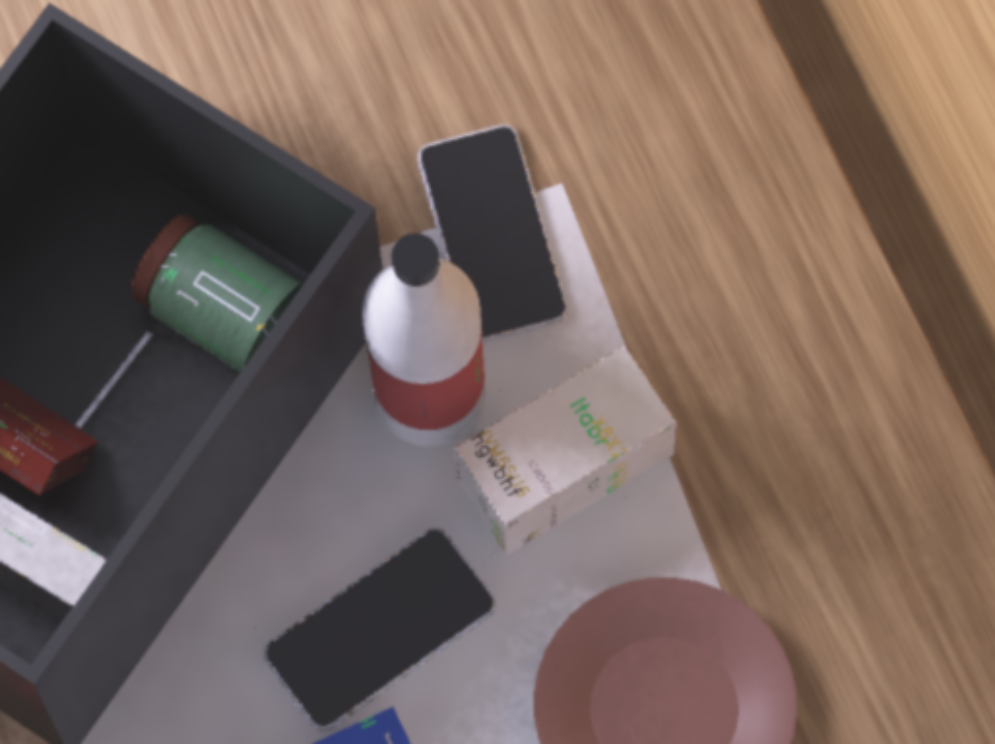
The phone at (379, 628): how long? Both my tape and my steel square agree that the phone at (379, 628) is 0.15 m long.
0.15 m
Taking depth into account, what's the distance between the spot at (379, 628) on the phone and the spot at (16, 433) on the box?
0.28 m
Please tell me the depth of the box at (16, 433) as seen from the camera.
3.15 m
